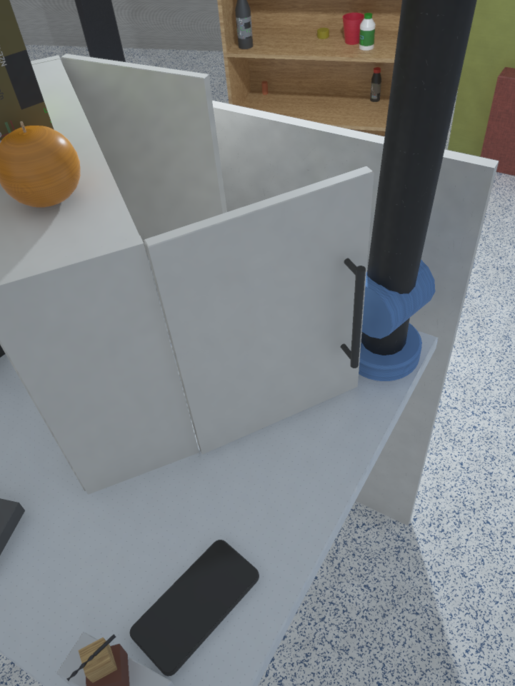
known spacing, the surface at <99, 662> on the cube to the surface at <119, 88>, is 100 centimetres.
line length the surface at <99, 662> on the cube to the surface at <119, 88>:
100 centimetres
